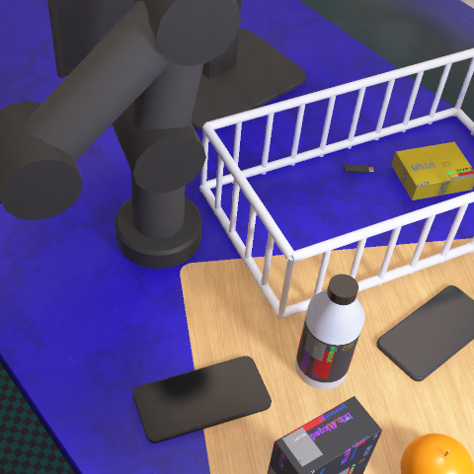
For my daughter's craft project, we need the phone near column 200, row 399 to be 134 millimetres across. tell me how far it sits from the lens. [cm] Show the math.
Physical size: about 6.9 cm
Edge pixels: (193, 370), (210, 426)
Size in the image = sqrt((210 - 193)^2 + (426 - 370)^2) = 59 px
Focal length: about 800 px
Depth = focal length * physical size / size in the image = 800 * 6.9 / 59 = 93.6 cm
